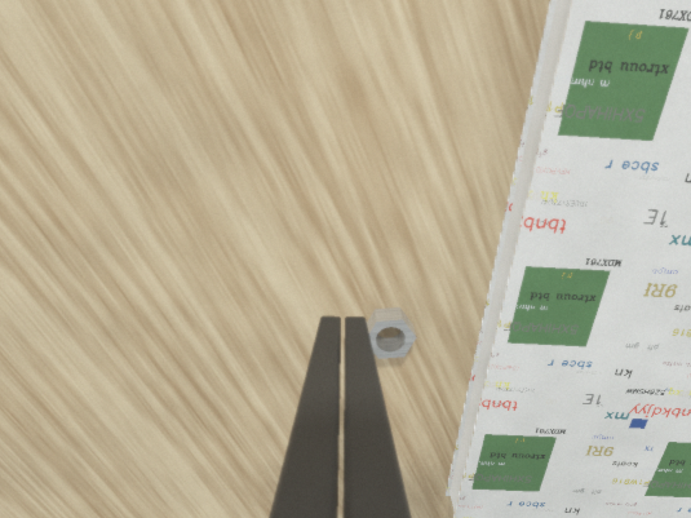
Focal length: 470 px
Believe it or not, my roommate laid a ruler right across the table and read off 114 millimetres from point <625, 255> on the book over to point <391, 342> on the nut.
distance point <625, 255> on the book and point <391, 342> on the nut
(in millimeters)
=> It's 114 millimetres.
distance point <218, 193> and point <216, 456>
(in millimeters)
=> 164 millimetres
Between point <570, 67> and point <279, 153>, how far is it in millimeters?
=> 119 millimetres
